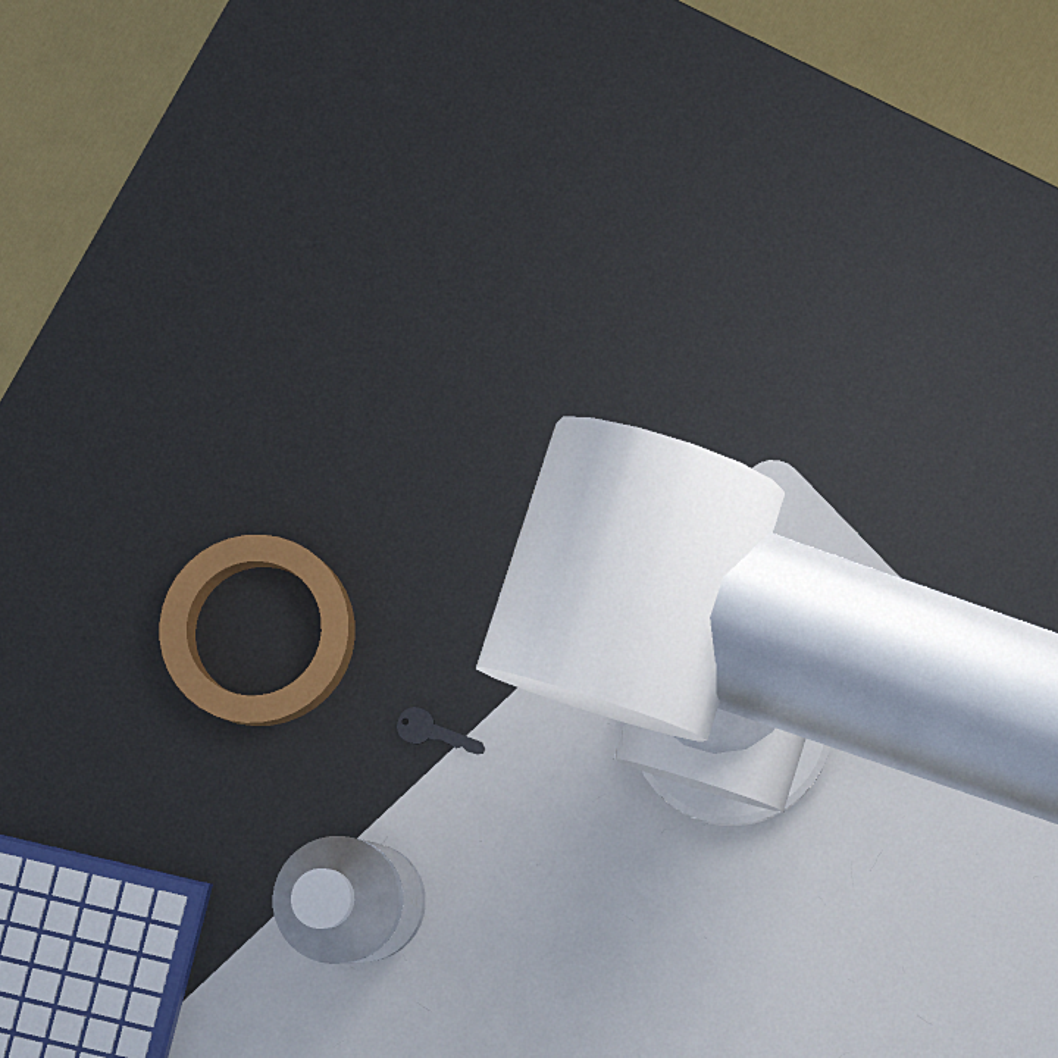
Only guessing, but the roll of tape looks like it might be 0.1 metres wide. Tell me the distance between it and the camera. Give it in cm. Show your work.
Physical size ≈ 10.9 cm
Opposite edges: (188, 563), (323, 698)
Size in pixels = √((323 - 188)² + (698 - 563)²) = 191 px
Focal length ≈ 2610 px
Distance from the camera = focal length × physical size / size in pixels = 2610 × 10.9 / 191 = 148.9 cm
